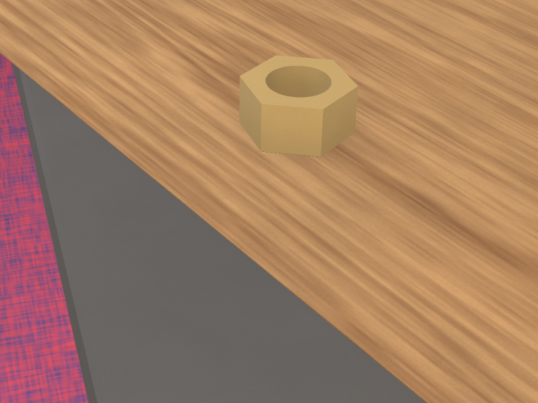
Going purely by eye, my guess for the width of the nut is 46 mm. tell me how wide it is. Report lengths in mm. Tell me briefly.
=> Approximately 43 mm.
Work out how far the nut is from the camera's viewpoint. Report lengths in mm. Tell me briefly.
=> Its depth is about 391 mm.
